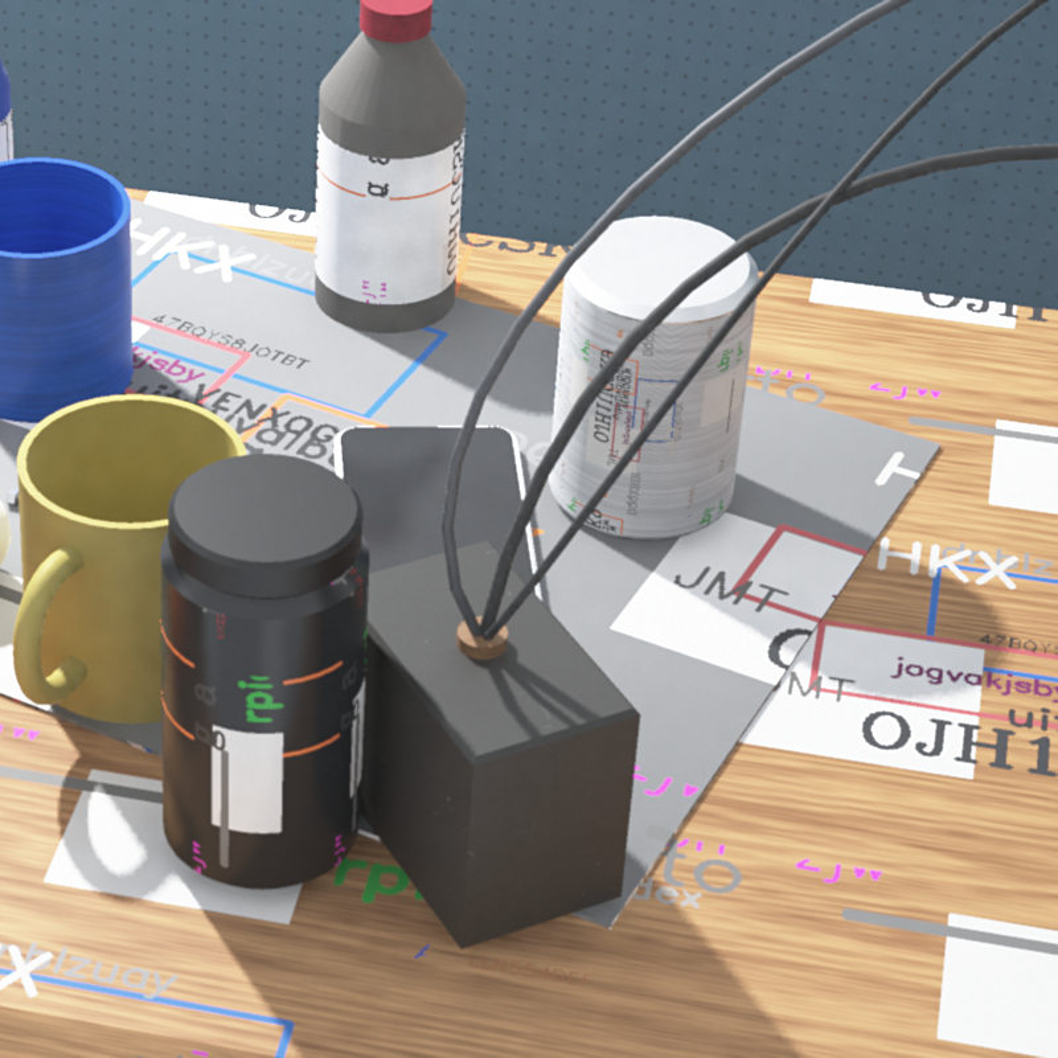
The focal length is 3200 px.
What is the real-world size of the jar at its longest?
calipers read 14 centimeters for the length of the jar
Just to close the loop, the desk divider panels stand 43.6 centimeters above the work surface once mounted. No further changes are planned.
14 centimeters.

